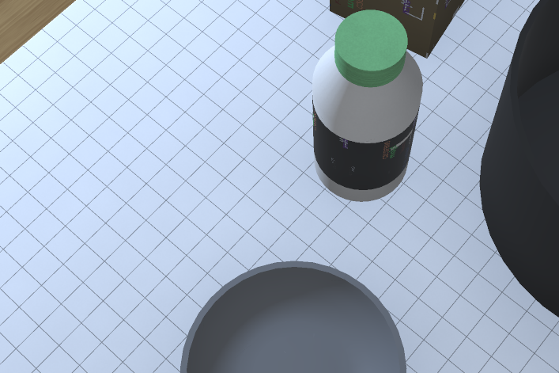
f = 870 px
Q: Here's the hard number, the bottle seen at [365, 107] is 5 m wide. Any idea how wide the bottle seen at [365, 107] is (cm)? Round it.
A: I think there's been a mix-up: it looks like 5 cm, not 5 m.
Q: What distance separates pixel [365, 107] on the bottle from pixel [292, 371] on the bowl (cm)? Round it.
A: Estimated: 13 cm.
